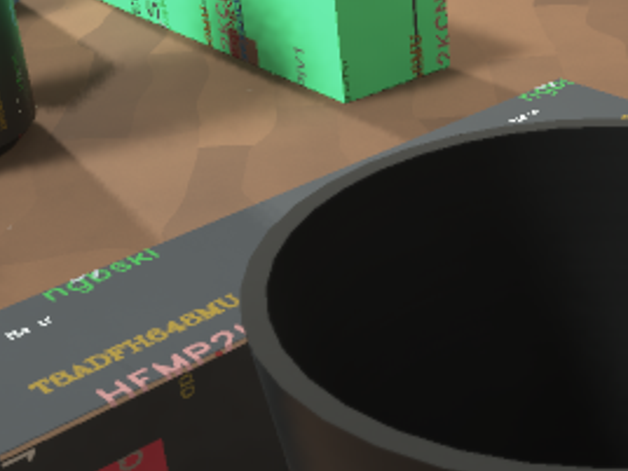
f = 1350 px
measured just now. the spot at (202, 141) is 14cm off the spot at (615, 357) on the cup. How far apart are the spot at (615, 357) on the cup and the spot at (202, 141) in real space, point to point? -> Using the given value, 14cm.
